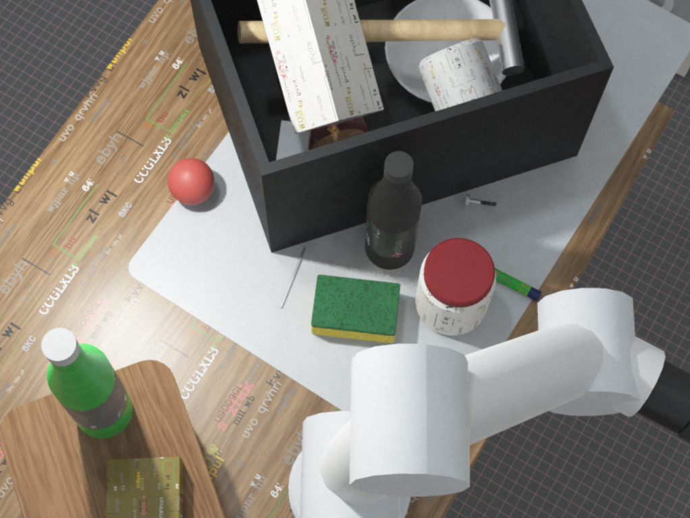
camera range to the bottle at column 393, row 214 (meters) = 1.37
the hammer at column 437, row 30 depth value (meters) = 1.49
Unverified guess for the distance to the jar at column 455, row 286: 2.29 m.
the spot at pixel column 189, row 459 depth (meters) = 1.3
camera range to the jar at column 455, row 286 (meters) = 1.39
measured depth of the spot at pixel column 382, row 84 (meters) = 1.6
